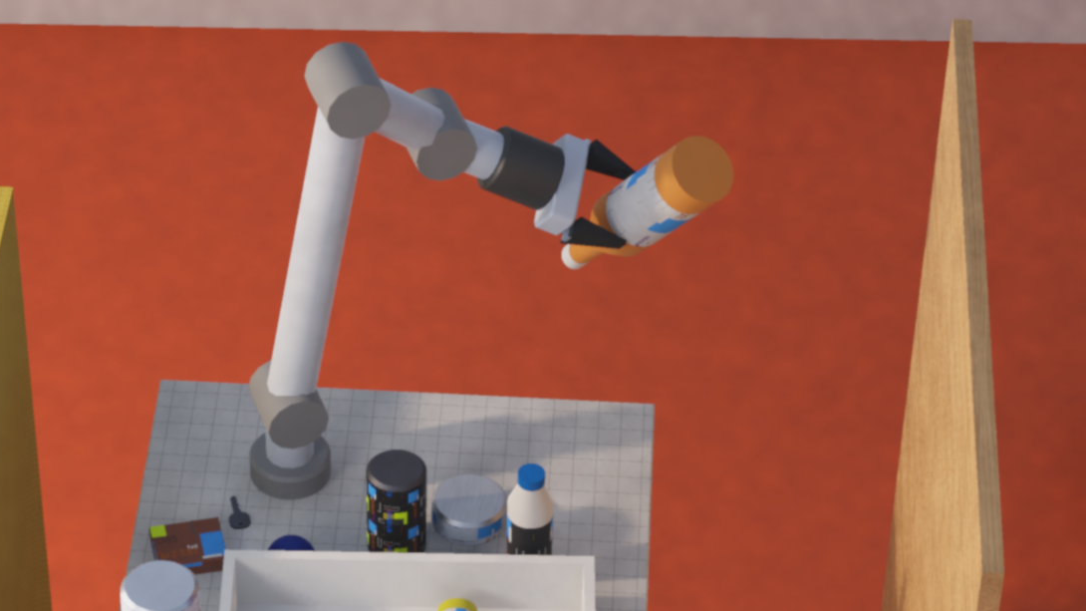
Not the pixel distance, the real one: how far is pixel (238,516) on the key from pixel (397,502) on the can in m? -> Close to 0.22m.
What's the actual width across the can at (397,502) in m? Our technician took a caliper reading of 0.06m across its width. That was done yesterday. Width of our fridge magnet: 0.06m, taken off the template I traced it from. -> I'll go with the given 0.06m.
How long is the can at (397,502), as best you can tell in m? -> It's 0.11m long.
